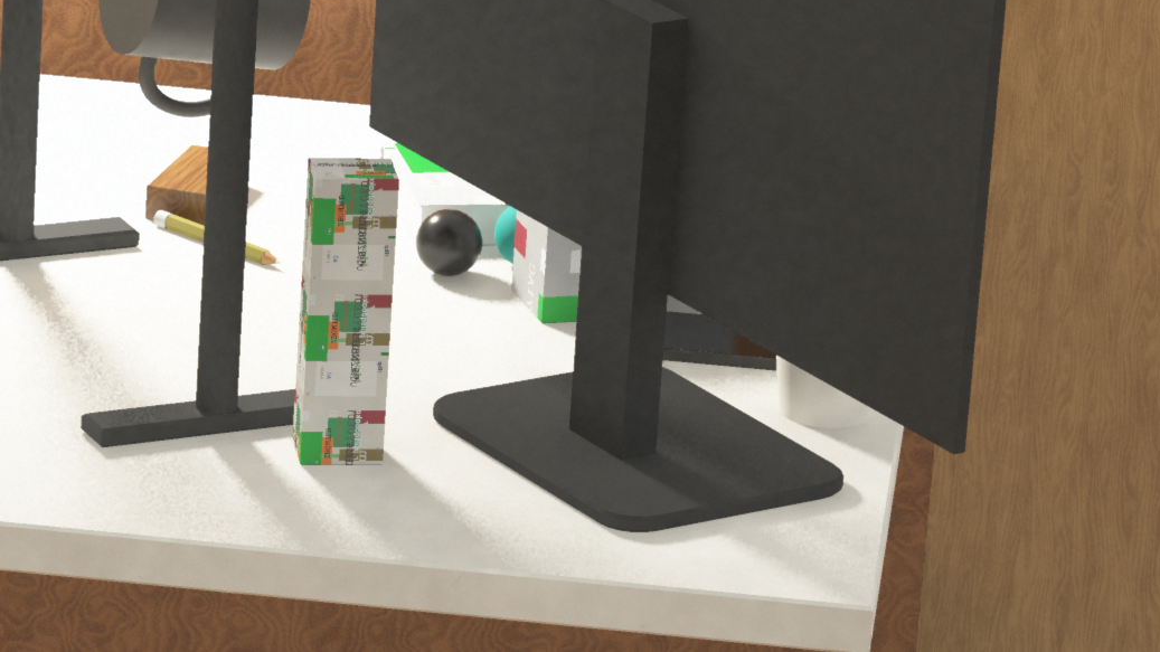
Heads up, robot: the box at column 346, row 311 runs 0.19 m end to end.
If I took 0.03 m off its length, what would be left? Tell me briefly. Going by the figure you gave, it's 0.16 m.
